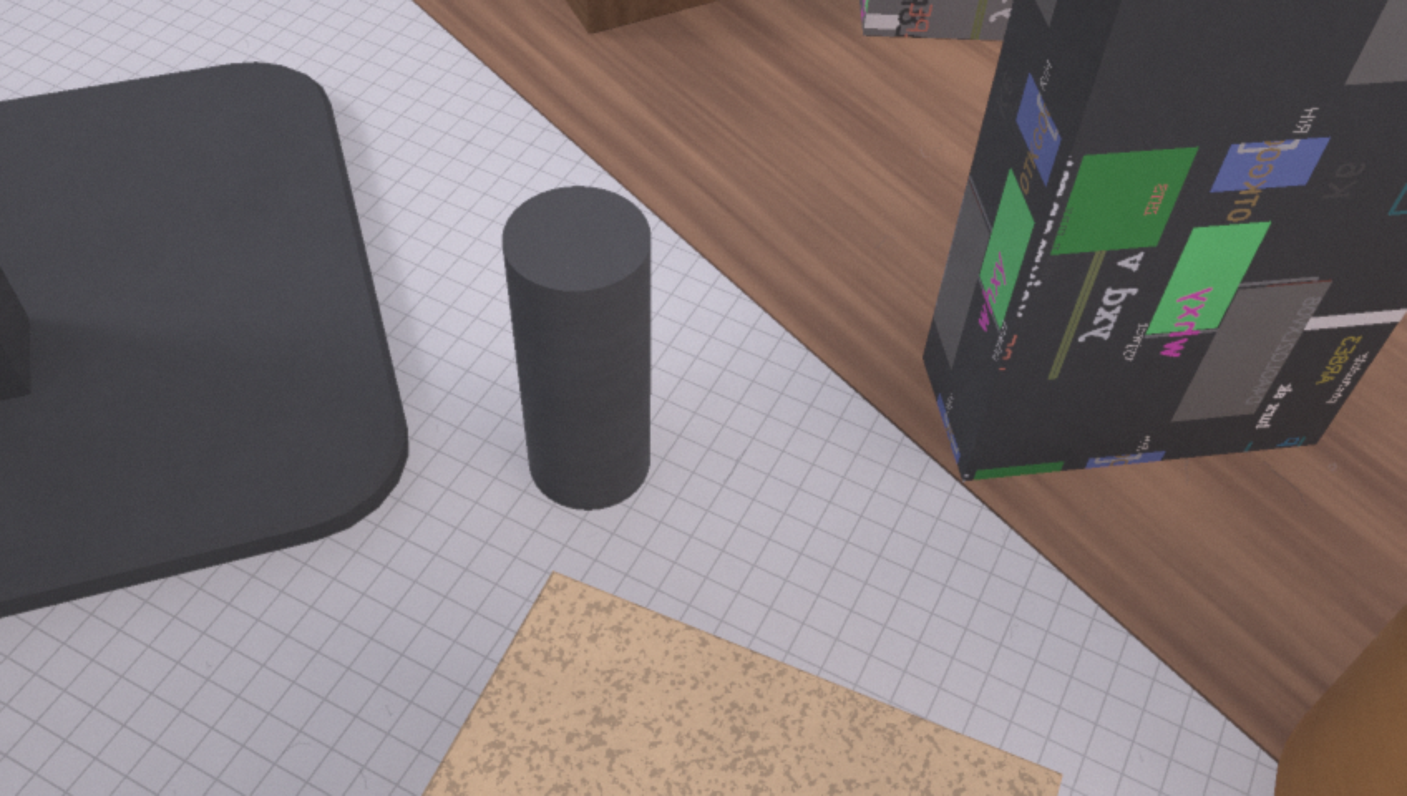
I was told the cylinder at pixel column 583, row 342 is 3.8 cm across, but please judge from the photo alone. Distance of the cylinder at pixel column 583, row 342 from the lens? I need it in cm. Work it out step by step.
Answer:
Actual size ≈ 2.8 cm
Edges: (515, 348), (649, 348)
Size in pixels = 649 - 515 = 134 px
Focal length ≈ 1310 px
Distance = focal length · actual size / size in pixels = 1310 · 2.8 / 134 = 27.4 cm
